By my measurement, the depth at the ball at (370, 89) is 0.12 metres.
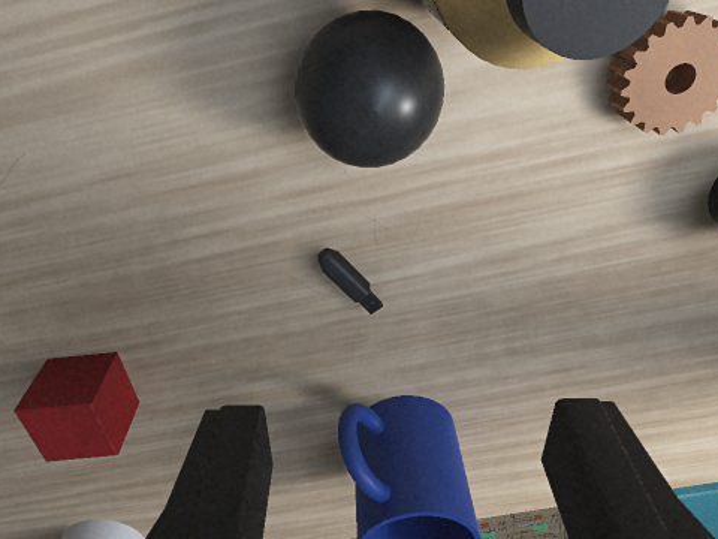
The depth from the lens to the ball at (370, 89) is 0.12 metres.
